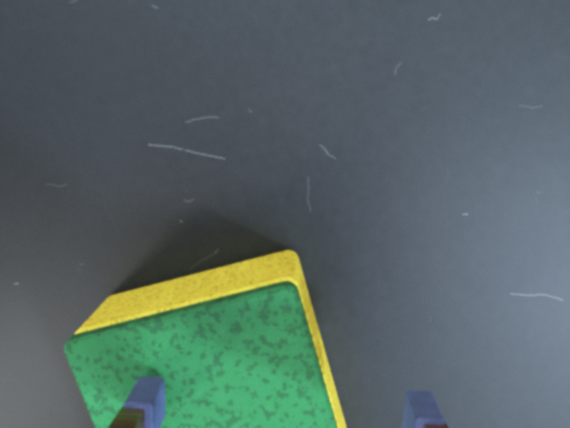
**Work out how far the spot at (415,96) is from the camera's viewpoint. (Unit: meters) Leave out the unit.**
0.176

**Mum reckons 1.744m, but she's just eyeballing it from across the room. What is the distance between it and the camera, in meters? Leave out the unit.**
0.176

